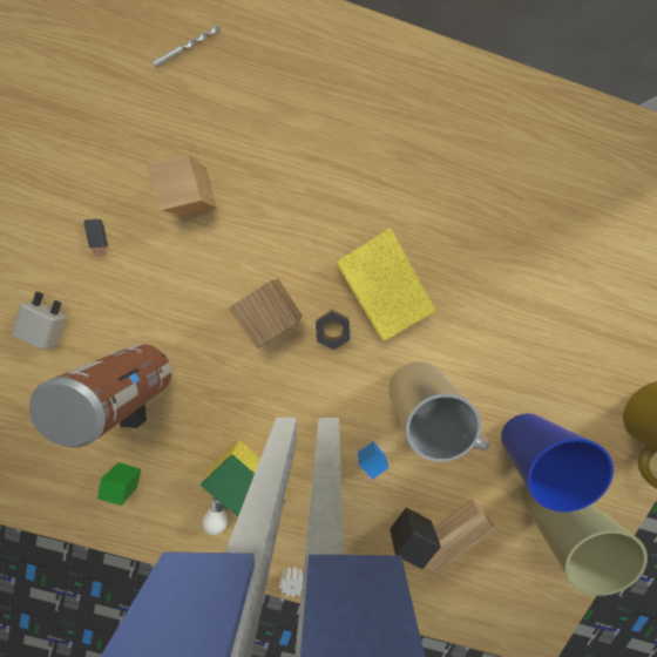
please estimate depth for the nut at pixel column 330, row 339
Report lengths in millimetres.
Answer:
359
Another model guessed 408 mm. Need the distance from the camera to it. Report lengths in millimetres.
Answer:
359
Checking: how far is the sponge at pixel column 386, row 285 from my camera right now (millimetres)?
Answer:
330
